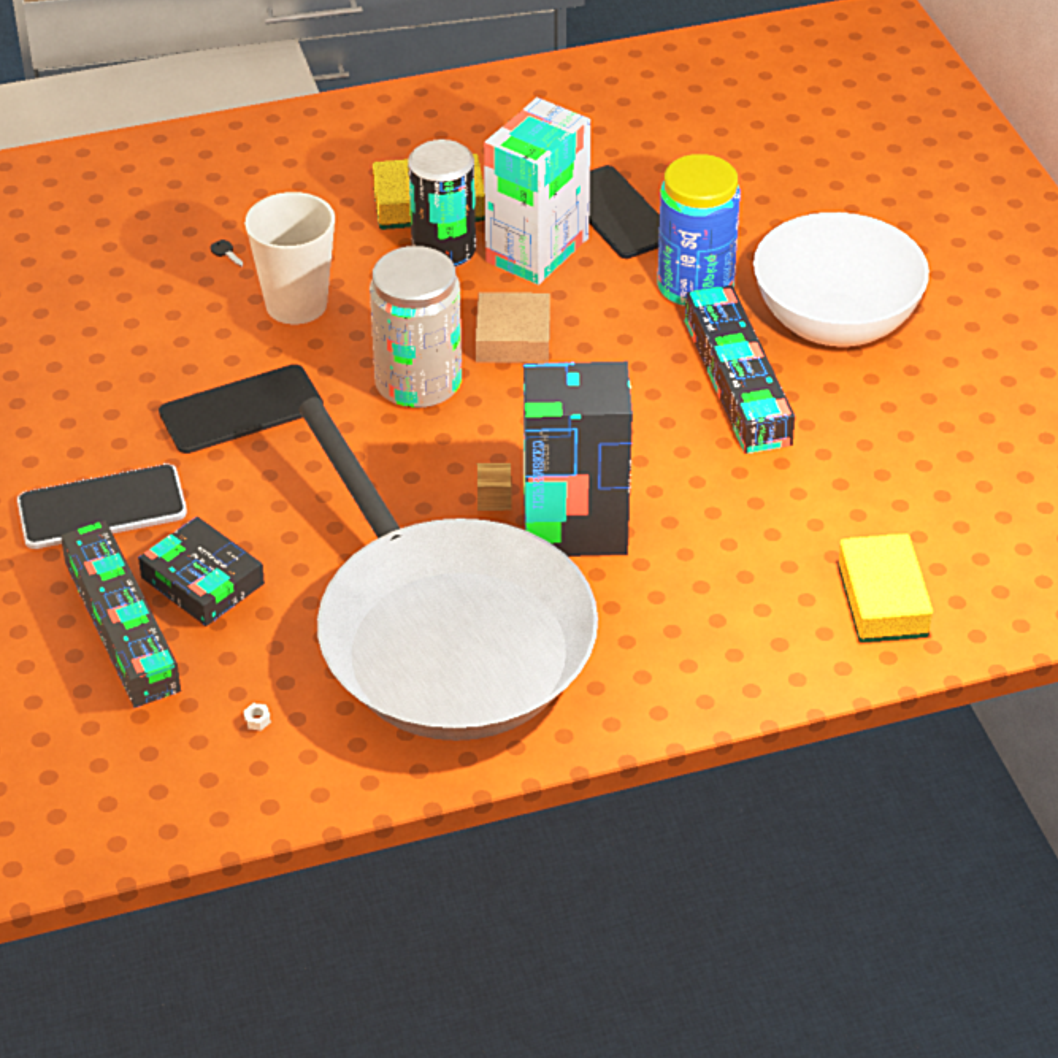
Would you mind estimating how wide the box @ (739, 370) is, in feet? 0.2 ft
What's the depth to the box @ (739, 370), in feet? 8.1 ft
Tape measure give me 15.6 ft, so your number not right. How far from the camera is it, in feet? 15.6 ft
